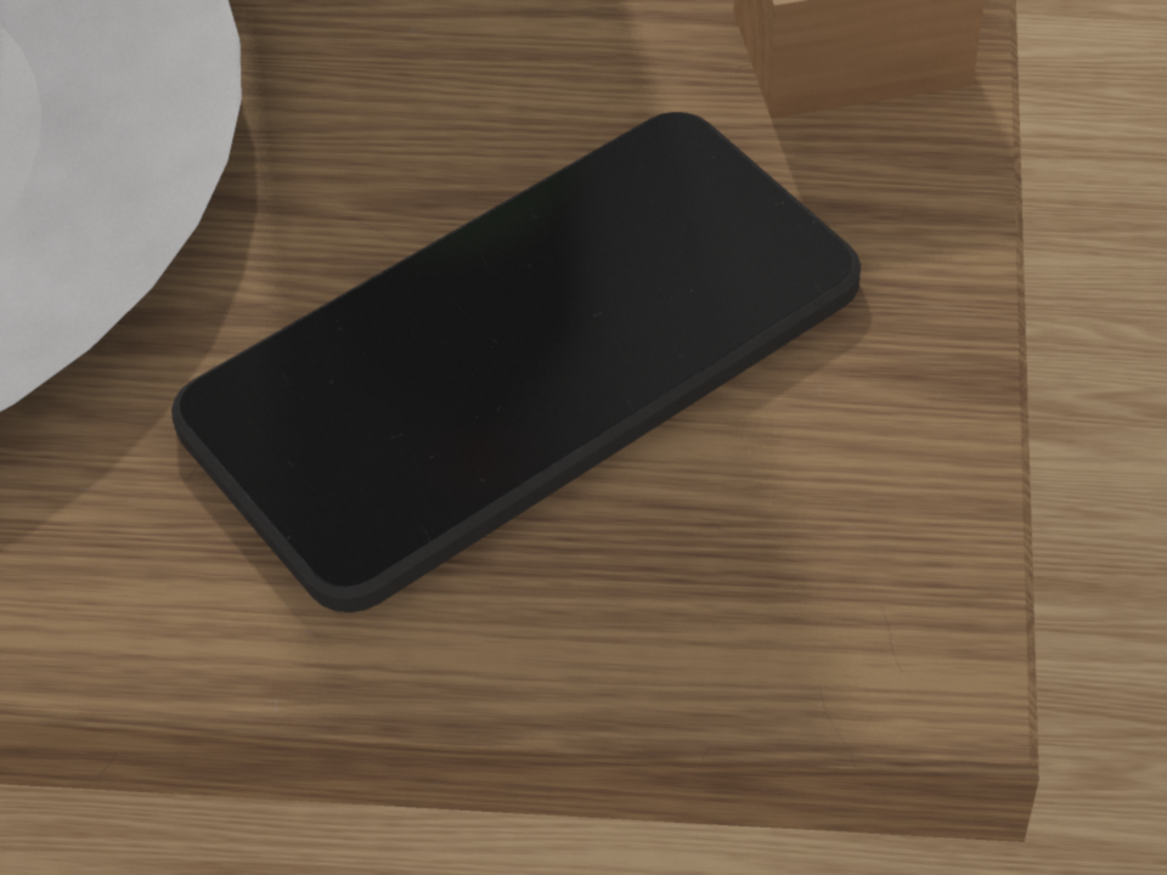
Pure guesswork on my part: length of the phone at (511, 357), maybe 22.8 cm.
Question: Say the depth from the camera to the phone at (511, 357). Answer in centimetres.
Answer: 49

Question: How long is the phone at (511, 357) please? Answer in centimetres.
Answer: 14.4

